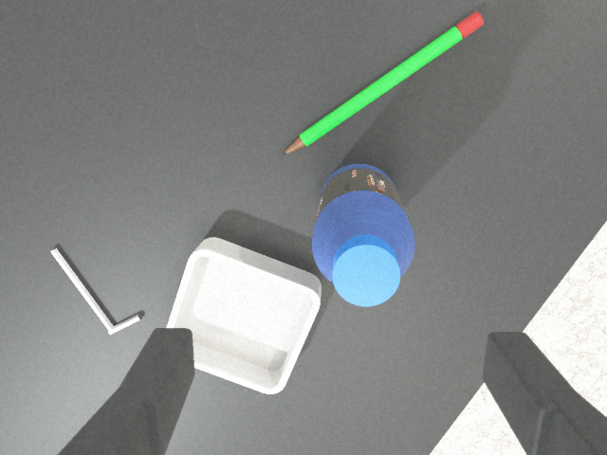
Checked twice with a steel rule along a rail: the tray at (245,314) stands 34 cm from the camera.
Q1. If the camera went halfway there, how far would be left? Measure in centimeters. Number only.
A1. 17

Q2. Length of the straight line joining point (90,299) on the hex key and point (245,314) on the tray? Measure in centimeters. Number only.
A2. 11.3

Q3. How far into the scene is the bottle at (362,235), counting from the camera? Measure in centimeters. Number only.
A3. 20.5

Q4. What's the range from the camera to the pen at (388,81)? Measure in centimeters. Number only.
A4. 27.7

